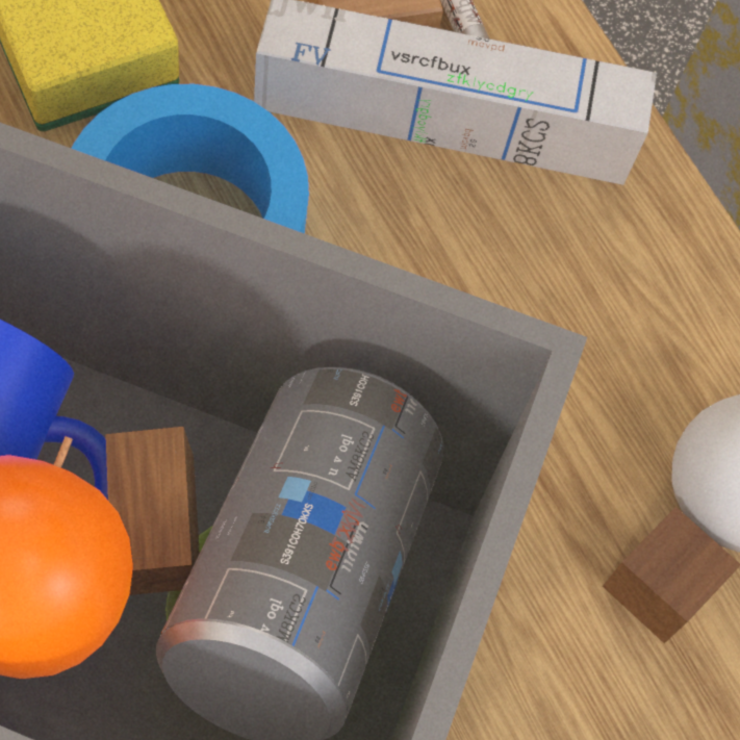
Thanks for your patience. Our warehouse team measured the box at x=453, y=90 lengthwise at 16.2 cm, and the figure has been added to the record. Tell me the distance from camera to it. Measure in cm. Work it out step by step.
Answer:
Real size = 16.2 cm (as stated)
Edges: (257, 51), (647, 130)
Size in the image = √((647 − 257)² + (130 − 51)²) = 398 px
Focal length ≈ 1520 px
Depth = focal length × real size ÷ size in the image = 1520 × 16.2 ÷ 398 = 61.9 cm
